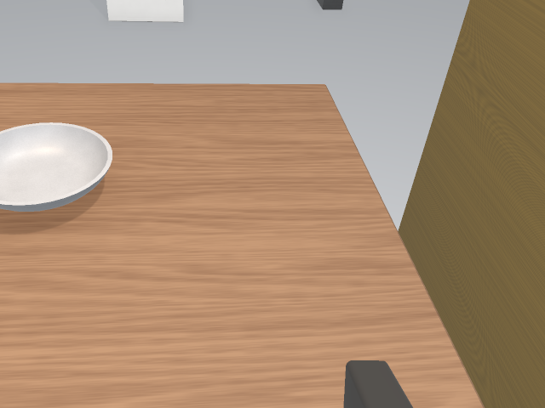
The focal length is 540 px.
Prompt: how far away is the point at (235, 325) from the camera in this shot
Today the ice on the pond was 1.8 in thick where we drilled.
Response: 10.6 in.

